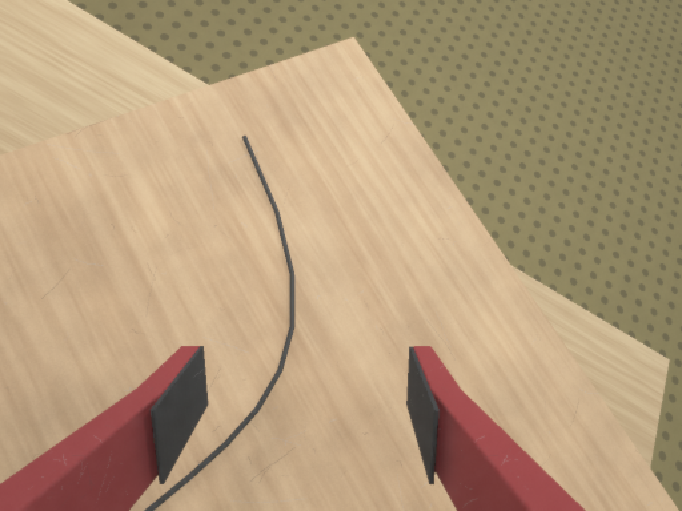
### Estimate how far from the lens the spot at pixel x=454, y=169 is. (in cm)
104.5

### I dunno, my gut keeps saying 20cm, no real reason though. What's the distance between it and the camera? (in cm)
104.5

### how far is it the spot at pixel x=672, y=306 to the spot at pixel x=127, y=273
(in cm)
136.9

